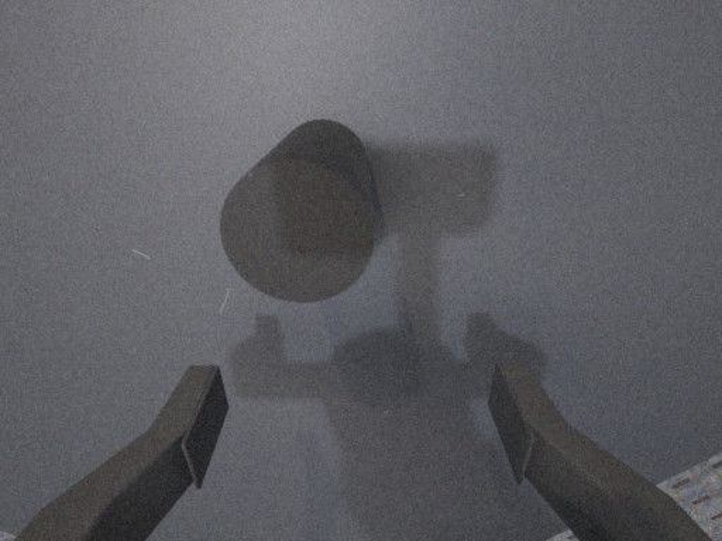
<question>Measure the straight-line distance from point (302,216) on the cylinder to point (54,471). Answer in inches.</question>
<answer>10.9</answer>
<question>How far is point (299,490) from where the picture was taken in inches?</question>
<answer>10</answer>
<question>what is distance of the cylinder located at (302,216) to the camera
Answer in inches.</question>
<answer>3.5</answer>
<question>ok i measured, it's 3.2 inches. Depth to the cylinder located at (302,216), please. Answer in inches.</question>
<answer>3.2</answer>
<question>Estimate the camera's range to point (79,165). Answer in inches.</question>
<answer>5.6</answer>
